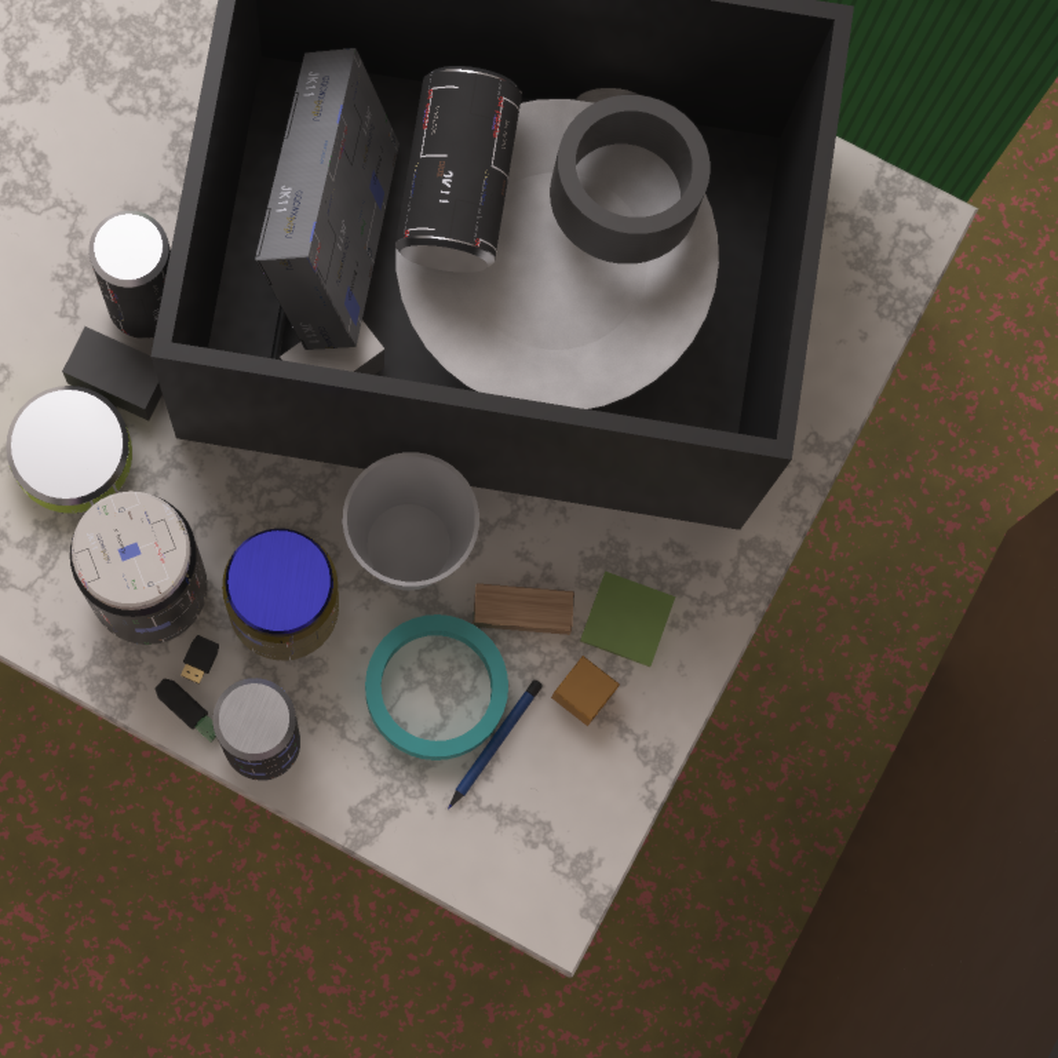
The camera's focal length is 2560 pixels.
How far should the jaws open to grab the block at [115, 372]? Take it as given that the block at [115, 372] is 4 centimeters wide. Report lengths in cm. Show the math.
Real span ~ 4.0 cm (as stated)
No estimate is needed, so the answer is 4.0 cm.
